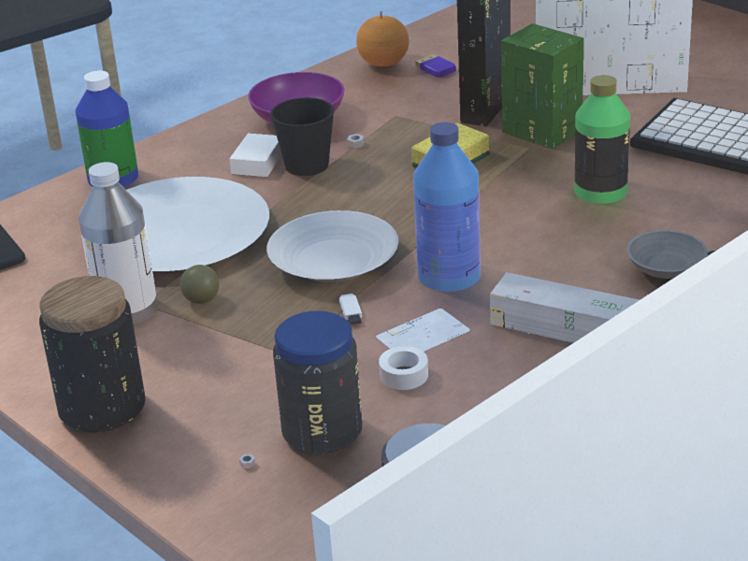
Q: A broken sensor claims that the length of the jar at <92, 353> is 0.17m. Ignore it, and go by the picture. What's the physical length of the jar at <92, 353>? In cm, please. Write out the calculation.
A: Depth ≈ 150.8 cm
Edges: (77, 277), (107, 430)
Size in the image = √((107 − 77)² + (430 − 277)²) = 156 px
Focal length ≈ 1550 px
Real size = depth × size in the image ÷ focal length = 150.8 × 156 ÷ 1550 = 15.2 cm
